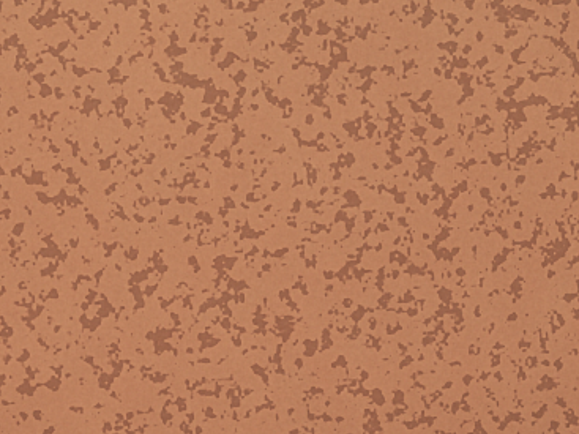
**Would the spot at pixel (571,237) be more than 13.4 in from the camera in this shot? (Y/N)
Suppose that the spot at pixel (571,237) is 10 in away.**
N.

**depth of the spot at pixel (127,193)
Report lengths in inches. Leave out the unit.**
9.8

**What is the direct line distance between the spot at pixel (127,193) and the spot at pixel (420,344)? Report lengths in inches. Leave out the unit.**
1.5

